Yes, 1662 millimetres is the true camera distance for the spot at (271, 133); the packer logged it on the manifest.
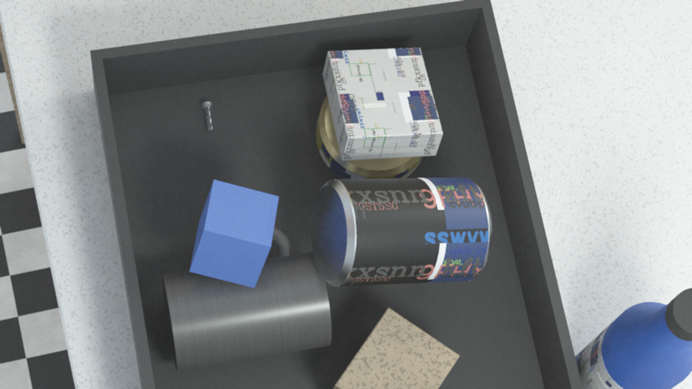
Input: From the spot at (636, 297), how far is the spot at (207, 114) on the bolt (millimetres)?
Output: 466 millimetres
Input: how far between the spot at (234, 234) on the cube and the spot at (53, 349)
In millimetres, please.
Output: 1217 millimetres
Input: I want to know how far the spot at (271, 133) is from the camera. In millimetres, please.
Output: 1662 millimetres
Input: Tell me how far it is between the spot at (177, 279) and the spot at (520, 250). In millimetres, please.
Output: 341 millimetres
